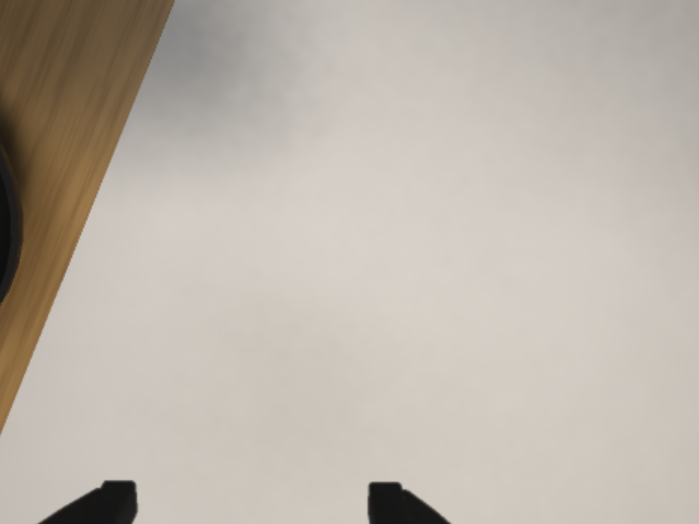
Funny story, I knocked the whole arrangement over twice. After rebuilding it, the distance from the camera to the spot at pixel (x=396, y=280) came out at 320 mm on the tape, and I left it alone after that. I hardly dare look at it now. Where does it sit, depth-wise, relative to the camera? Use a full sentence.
The distance from the camera to the spot at pixel (x=396, y=280) is 320 mm.

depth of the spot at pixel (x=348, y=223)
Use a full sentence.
The range from the camera to the spot at pixel (x=348, y=223) is 311 mm.

